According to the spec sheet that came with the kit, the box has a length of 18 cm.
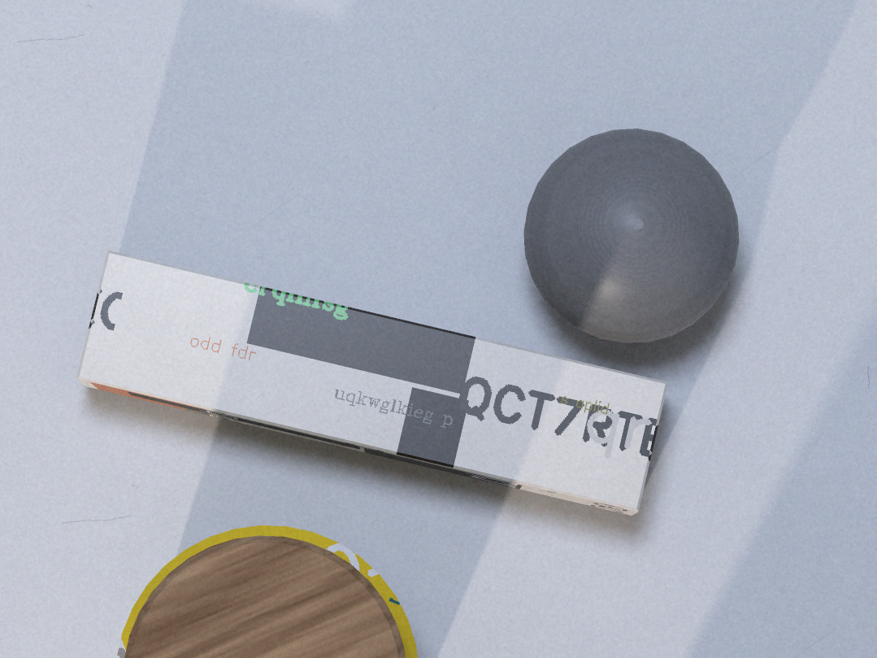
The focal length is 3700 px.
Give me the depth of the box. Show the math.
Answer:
Real span ≈ 18.0 cm (your figure)
Opposite edges: (91, 317), (652, 449)
Span in the image = √((652 − 91)² + (449 − 317)²) = 576 px
Depth = focal length × real span ÷ span in the image = 3700 × 18.0 ÷ 576 = 115.6 cm
